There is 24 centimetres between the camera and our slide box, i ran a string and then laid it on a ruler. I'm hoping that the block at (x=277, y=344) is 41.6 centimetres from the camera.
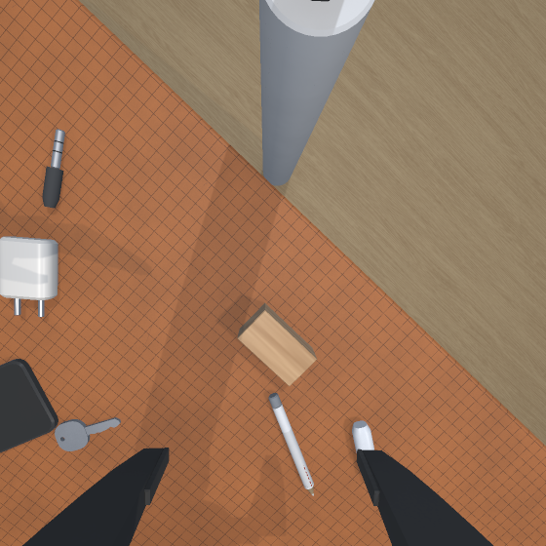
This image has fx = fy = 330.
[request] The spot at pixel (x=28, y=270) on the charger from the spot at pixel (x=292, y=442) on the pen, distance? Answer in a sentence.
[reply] As the crow flies, the spot at pixel (x=28, y=270) on the charger to the spot at pixel (x=292, y=442) on the pen is 25.9 centimetres.
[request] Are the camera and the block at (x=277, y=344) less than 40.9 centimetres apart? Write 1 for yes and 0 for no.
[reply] 1
